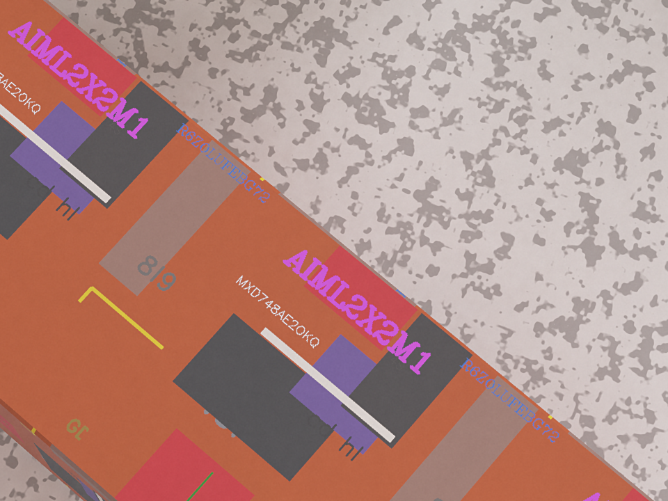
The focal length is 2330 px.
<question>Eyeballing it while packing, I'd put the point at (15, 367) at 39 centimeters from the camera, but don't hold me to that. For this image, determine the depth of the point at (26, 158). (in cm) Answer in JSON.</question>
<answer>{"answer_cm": 49}</answer>
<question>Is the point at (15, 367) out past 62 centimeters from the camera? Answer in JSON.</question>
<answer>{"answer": false}</answer>
